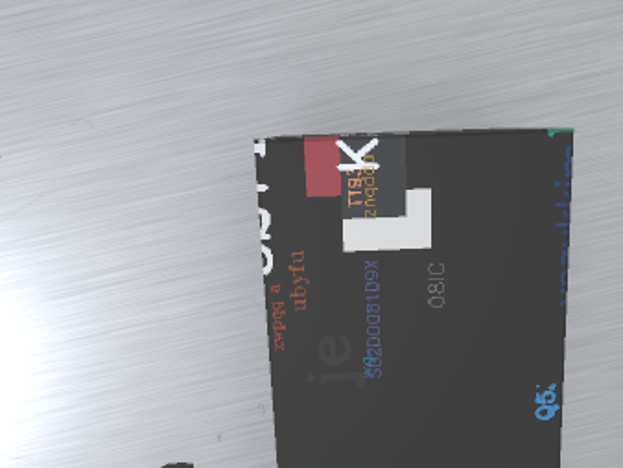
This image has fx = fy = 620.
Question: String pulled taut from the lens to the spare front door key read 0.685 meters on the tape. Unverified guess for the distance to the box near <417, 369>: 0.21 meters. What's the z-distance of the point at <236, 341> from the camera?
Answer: Roughly 0.201 meters

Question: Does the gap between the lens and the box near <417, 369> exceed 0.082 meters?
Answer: Yes

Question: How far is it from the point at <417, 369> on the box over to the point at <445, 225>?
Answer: Roughly 0.031 meters

